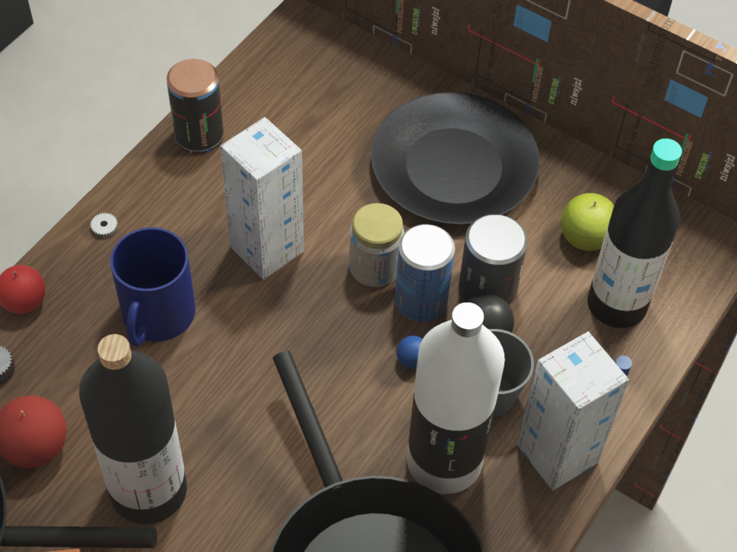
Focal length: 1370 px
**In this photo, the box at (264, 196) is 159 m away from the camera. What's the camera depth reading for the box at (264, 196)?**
159 m can't be right. It looks like about 159 cm.

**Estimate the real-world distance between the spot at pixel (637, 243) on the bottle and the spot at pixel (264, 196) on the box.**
43 cm.

